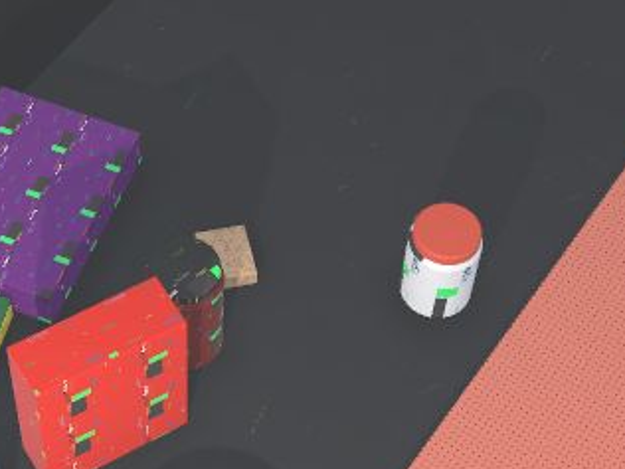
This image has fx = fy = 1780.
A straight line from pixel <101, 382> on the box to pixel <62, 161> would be 1.2 feet long.
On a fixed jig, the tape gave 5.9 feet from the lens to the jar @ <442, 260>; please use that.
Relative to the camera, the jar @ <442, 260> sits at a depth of 5.9 feet.
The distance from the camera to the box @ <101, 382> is 5.4 feet.
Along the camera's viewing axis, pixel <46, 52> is 7.3 feet out.
